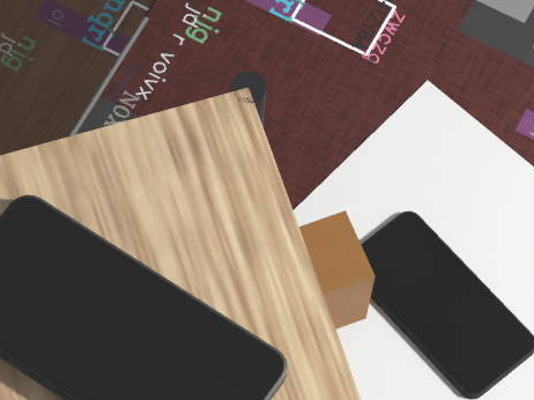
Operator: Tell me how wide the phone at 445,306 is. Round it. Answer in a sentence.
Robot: The physical width of the phone at 445,306 comes out to 7 cm.
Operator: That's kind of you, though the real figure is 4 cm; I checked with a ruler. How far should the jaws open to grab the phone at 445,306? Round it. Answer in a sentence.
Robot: The width of the phone at 445,306 is 4 cm.
